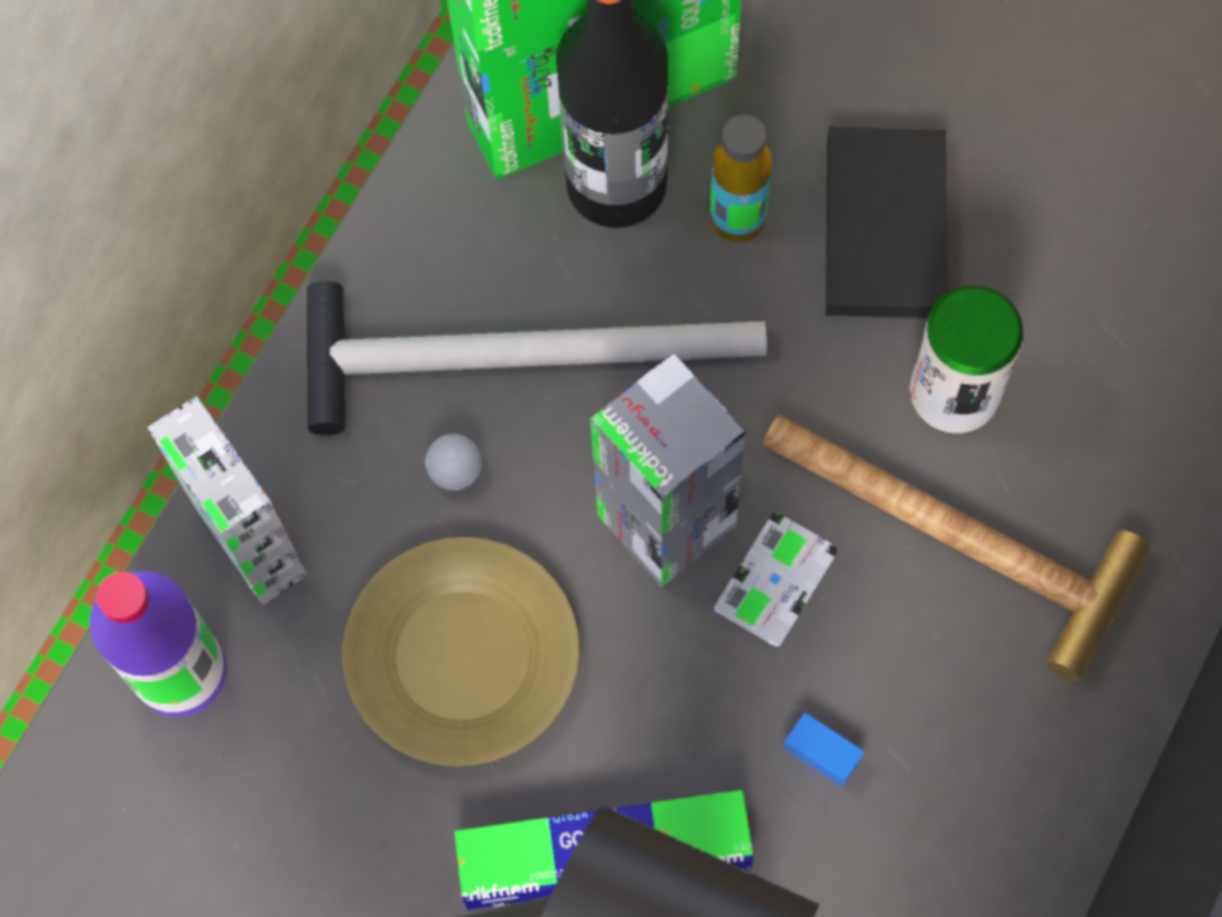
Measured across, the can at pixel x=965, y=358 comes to 0.06 metres.
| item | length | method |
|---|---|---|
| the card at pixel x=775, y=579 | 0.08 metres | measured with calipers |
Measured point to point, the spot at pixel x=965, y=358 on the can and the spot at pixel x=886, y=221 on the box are 0.17 metres apart.
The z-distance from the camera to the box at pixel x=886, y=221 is 1.65 metres.
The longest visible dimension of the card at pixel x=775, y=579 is 0.08 metres.
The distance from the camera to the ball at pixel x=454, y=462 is 1.57 metres.
